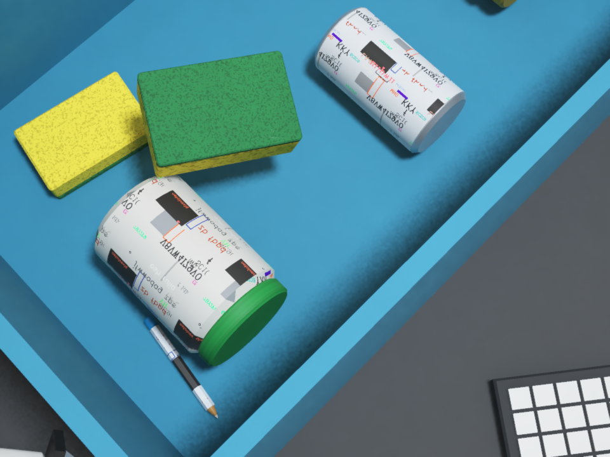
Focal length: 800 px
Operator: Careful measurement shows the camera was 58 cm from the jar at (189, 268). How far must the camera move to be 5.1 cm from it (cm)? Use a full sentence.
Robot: That comes to 52.9 cm.
